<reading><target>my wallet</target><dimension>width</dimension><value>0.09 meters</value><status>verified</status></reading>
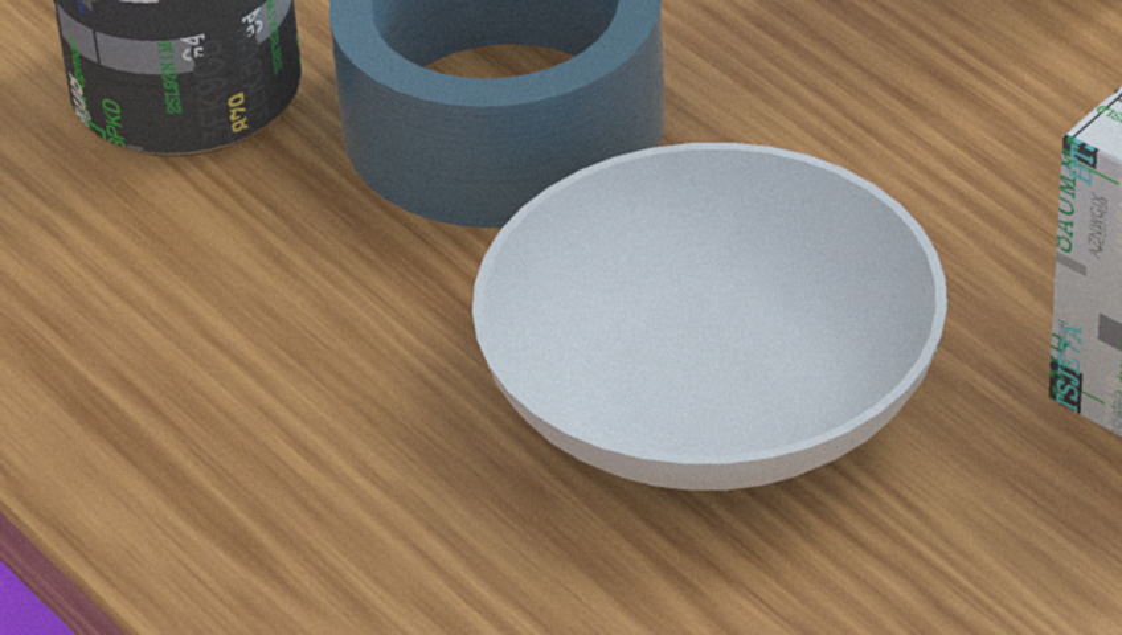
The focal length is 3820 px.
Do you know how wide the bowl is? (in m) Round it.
0.13 meters.
